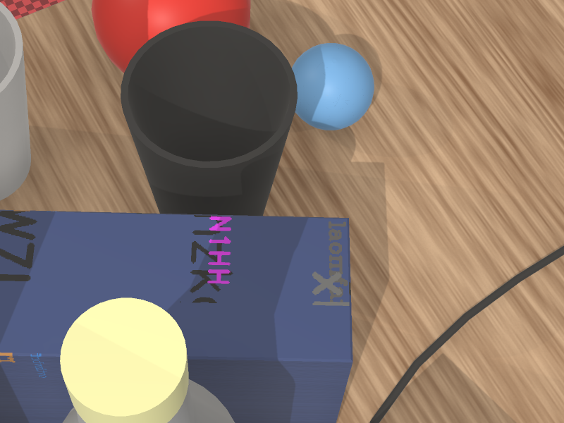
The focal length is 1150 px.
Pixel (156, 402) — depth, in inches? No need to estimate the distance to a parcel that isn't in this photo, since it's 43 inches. approx. 10.5 inches
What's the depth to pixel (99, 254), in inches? approx. 17.2 inches
